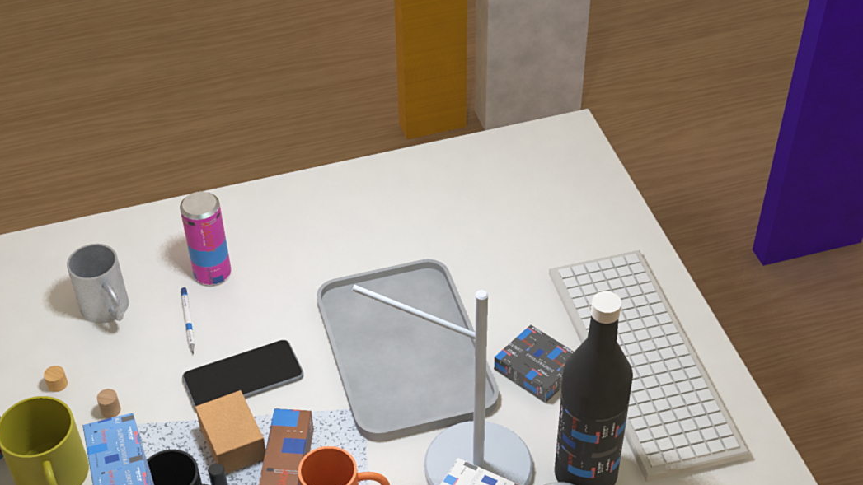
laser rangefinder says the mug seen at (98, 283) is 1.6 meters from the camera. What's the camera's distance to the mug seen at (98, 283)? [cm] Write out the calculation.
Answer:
Distance ≈ 160.0 cm (given)
There's nothing to calculate: the depth is 160.0 cm.
